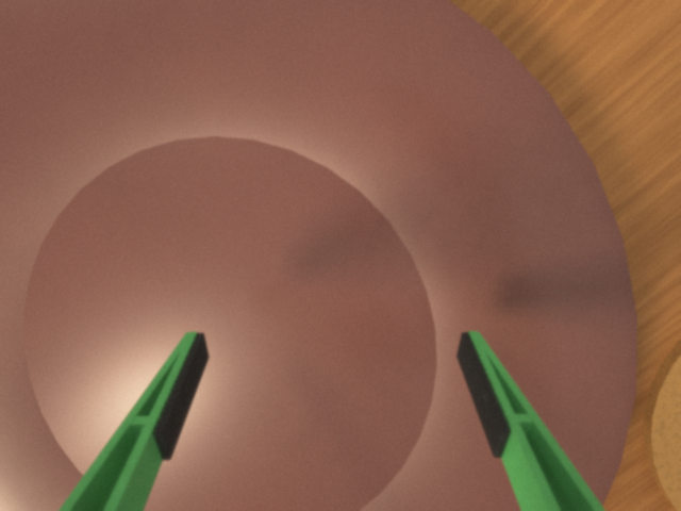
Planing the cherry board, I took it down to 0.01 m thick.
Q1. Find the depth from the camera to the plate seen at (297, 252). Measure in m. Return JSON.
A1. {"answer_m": 0.132}

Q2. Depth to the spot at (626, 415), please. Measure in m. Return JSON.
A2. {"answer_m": 0.116}

